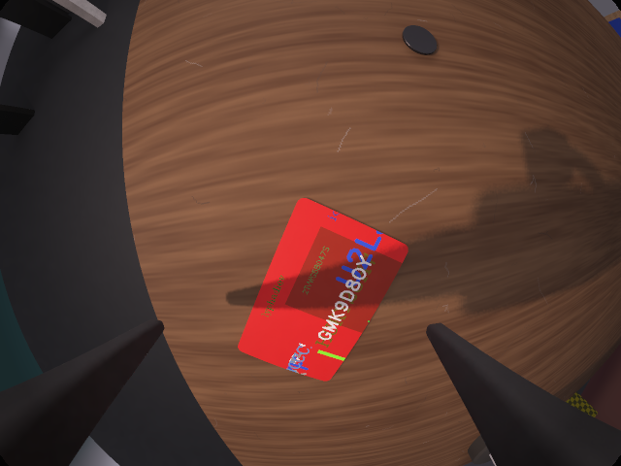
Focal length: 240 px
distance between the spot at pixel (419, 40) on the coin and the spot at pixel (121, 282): 156.4 cm
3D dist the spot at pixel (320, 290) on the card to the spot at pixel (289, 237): 2.8 cm
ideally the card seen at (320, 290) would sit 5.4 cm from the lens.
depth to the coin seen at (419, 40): 8.1 cm
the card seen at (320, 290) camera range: 10.4 cm
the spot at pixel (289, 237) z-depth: 10 cm
